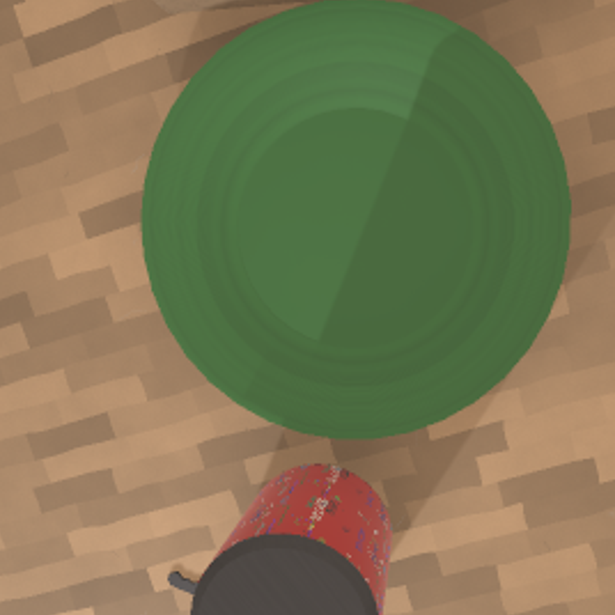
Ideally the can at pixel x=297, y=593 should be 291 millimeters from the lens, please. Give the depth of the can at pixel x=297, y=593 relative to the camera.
297 millimeters
